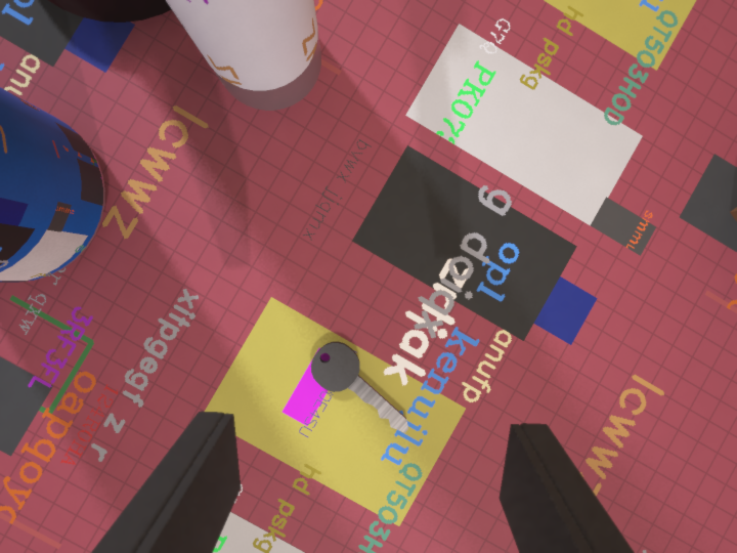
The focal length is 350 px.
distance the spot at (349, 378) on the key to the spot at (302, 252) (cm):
5.3
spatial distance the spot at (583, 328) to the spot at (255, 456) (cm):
14.3
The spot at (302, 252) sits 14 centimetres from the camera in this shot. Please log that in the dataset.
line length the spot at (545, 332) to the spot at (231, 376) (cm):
12.7
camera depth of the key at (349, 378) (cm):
13.7
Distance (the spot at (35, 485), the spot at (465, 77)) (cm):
23.2
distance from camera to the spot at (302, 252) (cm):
14
